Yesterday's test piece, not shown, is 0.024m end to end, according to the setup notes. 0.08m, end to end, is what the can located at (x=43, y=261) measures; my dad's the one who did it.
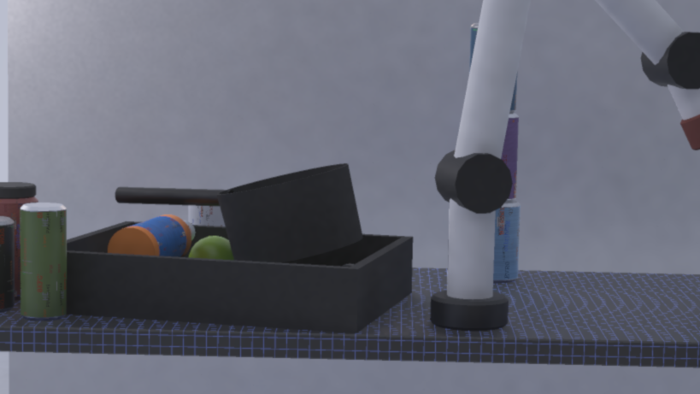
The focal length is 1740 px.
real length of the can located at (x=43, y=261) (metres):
0.08
